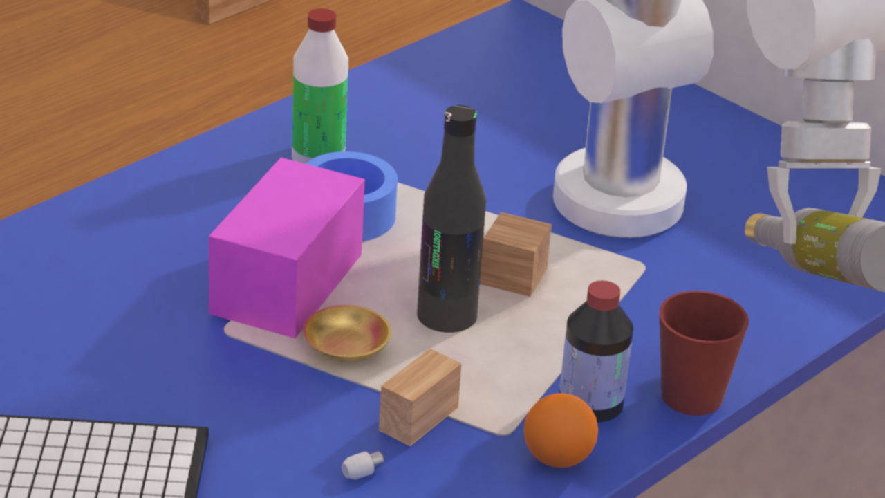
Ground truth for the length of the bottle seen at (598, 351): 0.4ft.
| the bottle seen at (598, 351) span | 0.4ft |
